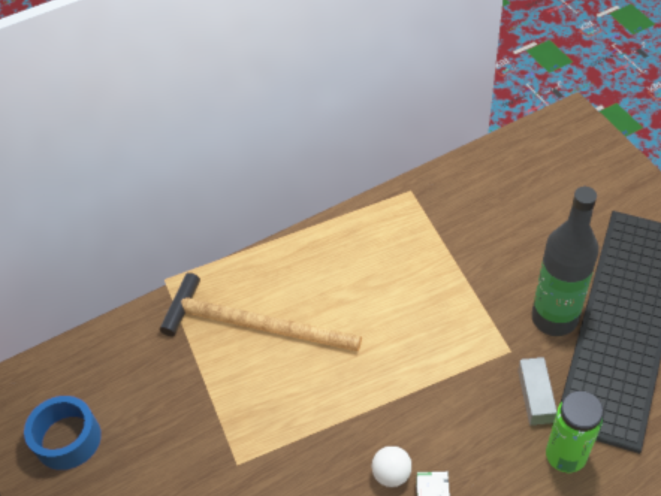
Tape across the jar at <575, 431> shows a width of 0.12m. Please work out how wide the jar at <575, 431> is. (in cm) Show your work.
Real span = 12.0 cm (from the question)
So the width is 12.0 cm.
